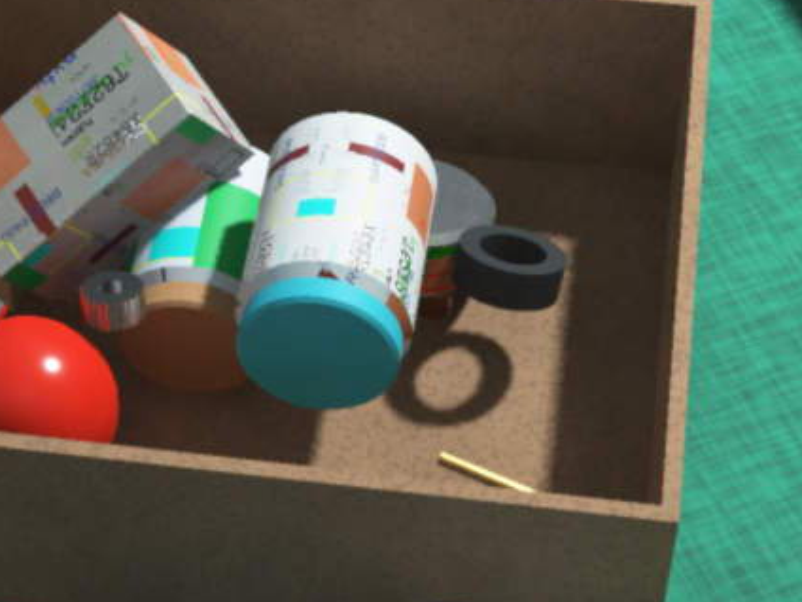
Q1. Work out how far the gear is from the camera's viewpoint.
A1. approximately 1.248 m

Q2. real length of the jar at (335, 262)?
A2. approximately 0.132 m

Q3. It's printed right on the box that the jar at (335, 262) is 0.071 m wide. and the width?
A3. 0.071 m

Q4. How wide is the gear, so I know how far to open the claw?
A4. approximately 0.026 m

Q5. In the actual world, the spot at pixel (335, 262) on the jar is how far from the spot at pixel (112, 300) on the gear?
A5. approximately 0.113 m

